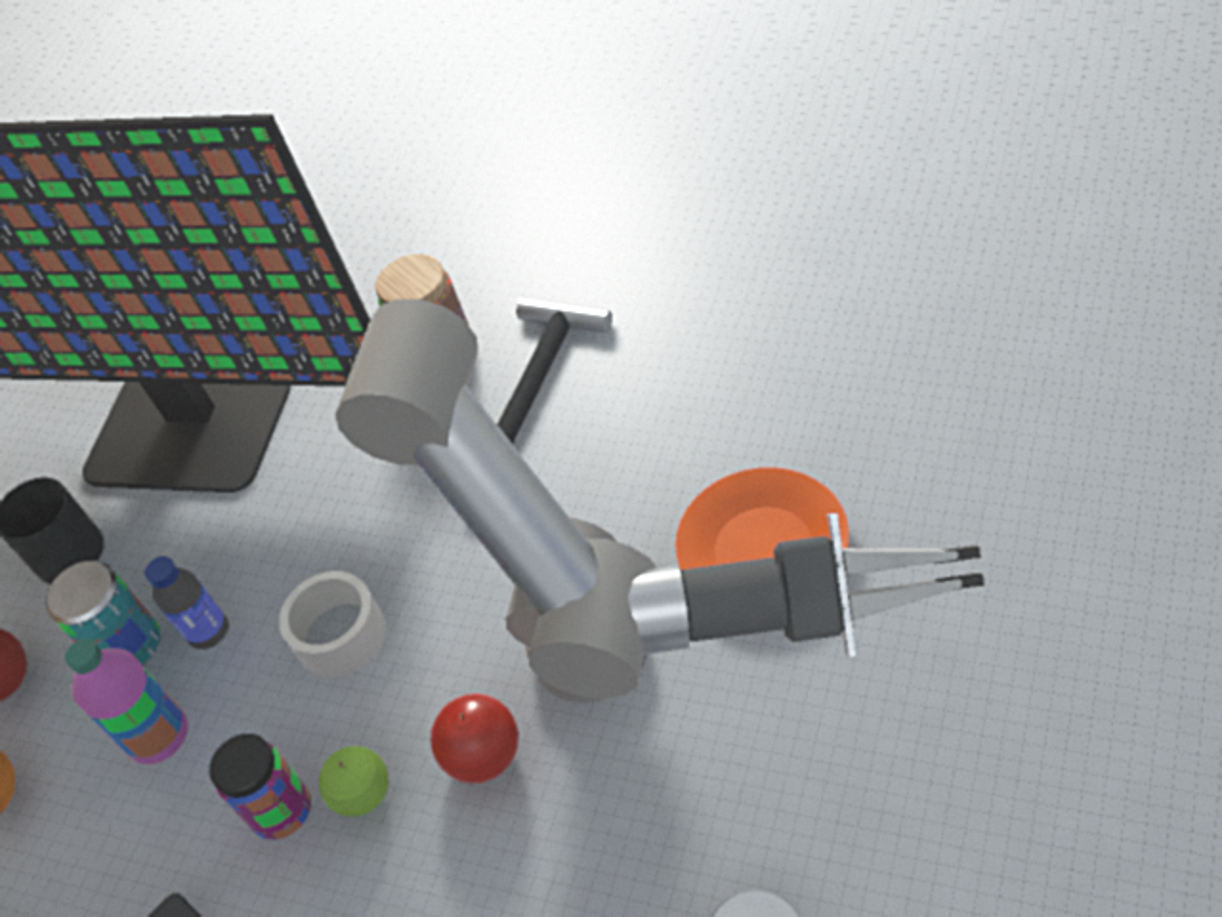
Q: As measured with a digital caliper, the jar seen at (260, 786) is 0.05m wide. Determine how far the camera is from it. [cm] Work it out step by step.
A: Actual span ≈ 5.0 cm, as given
Edge pixels: (233, 810), (286, 763)
Apparent span = √((286 − 233)² + (810 − 763)²) = 71 px
Focal length ≈ 1490 px
Distance = focal length × actual span / apparent span = 1490 × 5.0 / 71 = 104.9 cm
